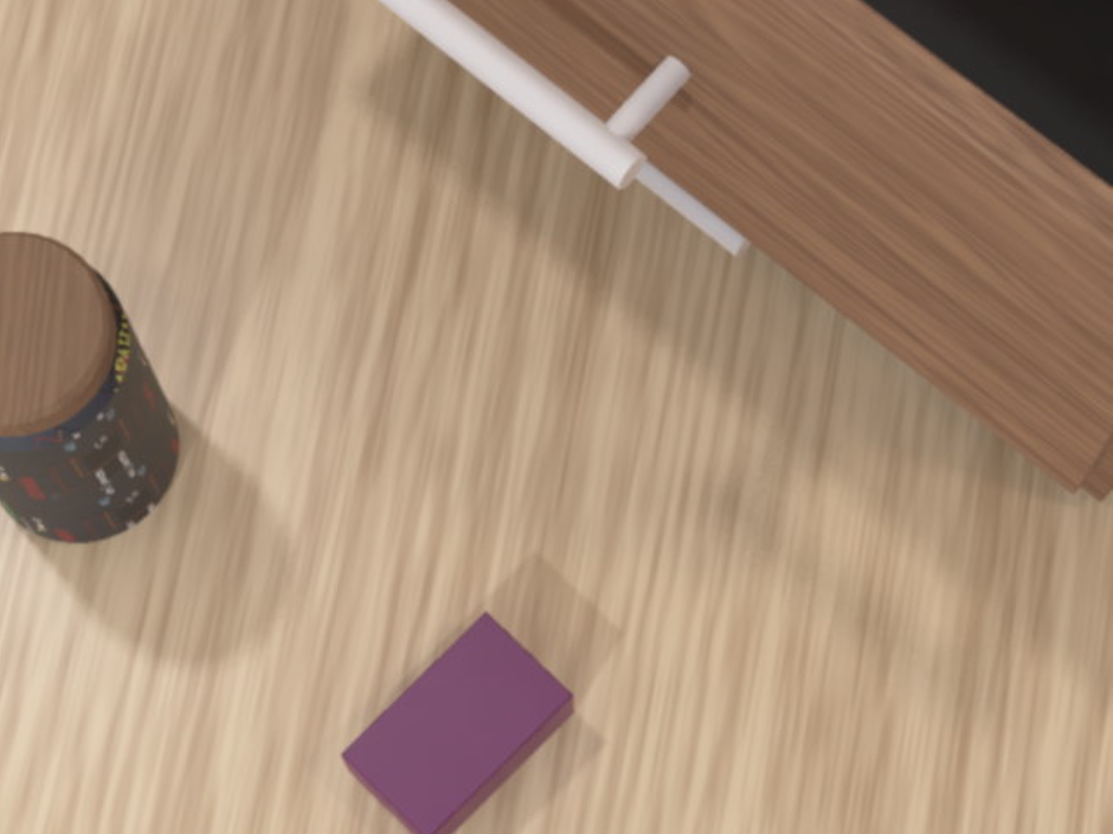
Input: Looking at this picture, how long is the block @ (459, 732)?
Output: 0.068 m
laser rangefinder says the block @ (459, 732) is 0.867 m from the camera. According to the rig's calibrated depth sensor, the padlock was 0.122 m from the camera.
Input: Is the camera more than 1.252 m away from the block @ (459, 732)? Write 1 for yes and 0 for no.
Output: 0
